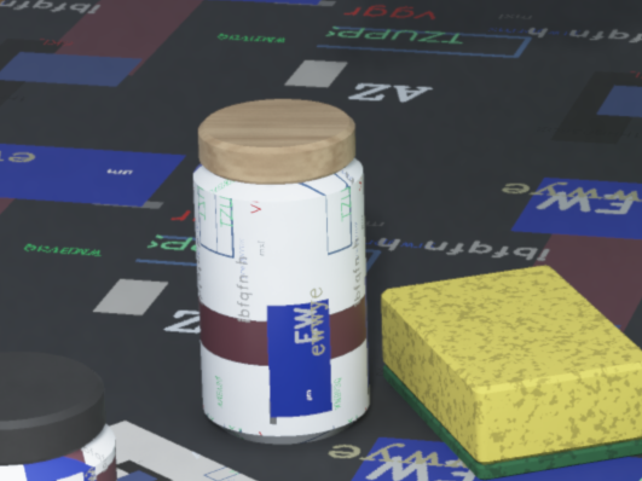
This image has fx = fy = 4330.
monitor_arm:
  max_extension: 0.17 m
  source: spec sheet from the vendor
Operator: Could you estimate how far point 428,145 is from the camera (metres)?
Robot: That's 1.98 m.
